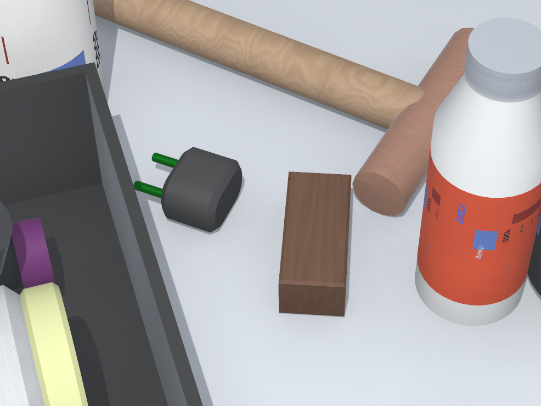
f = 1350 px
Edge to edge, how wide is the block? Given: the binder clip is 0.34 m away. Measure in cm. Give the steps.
Depth: about 58.5 cm
Edge pixels: (283, 242), (347, 245)
Size in the image = sqrt((347 - 283)^2 + (245 - 242)^2) = 64 px
Real size = depth * size in the image / focal length = 58.5 * 64 / 1350 = 2.8 cm
